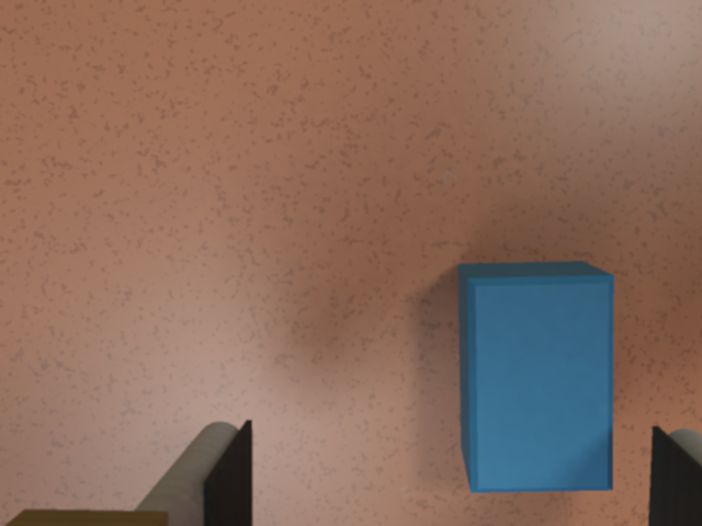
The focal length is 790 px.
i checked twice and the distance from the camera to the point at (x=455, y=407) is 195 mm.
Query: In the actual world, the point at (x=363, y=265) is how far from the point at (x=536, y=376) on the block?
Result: ~53 mm
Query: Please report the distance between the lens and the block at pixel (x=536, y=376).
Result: ~161 mm
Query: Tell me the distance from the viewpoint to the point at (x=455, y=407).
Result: 195 mm
